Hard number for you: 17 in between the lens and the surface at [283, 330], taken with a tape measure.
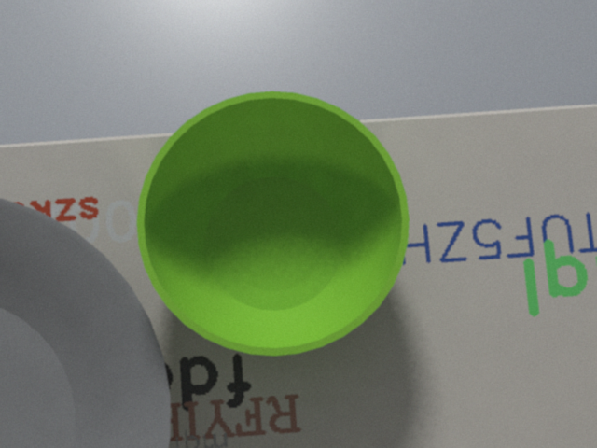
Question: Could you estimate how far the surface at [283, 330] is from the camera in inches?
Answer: 17 in.

